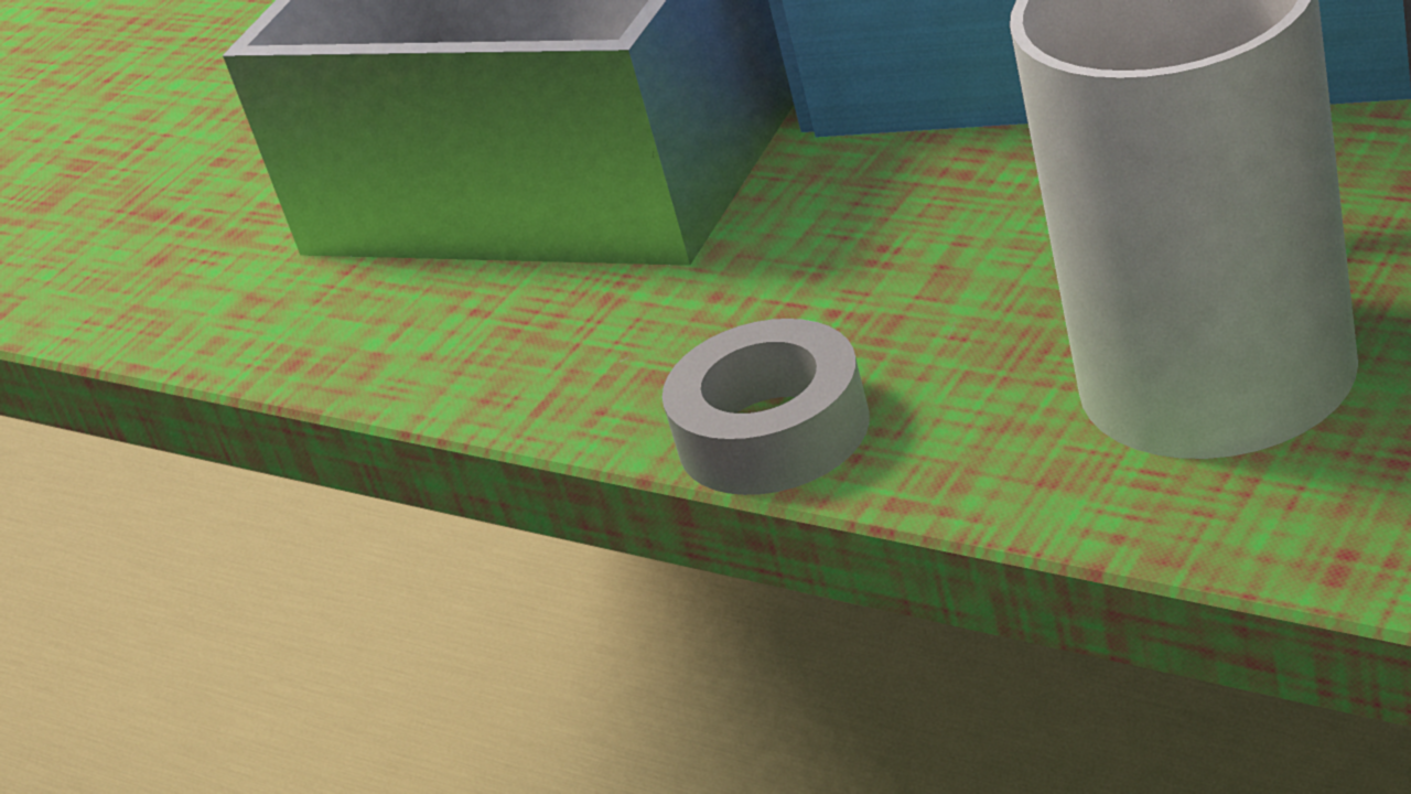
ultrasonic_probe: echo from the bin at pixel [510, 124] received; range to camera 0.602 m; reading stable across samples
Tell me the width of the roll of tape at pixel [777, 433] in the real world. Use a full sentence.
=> The width of the roll of tape at pixel [777, 433] is 0.04 m.
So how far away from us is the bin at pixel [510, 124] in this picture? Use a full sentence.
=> The z-distance from the camera to the bin at pixel [510, 124] is 0.602 m.
